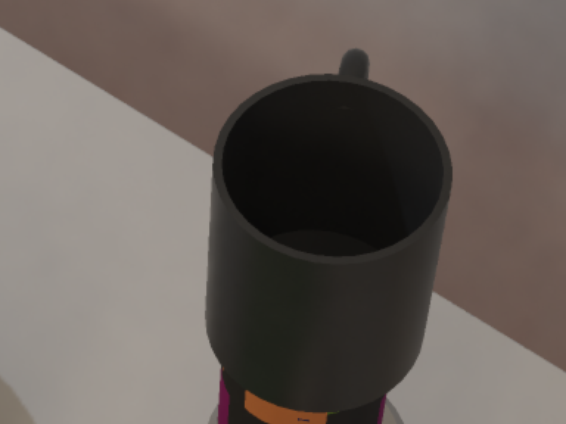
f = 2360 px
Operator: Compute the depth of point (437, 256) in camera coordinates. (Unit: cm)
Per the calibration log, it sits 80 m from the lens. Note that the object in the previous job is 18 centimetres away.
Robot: It looks closer to 80 centimetres, so I'd double-check that 80 m.
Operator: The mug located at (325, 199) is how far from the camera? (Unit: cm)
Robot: ~85.8 centimetres
